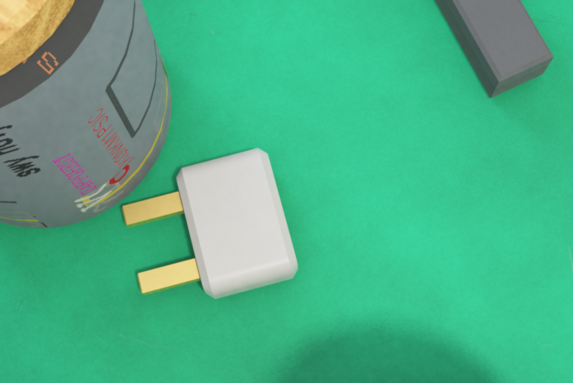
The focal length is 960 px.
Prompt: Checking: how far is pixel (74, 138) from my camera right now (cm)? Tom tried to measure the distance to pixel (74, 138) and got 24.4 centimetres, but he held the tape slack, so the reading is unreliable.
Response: 24.3

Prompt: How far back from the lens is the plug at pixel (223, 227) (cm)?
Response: 29

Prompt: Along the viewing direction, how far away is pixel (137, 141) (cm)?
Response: 27.9

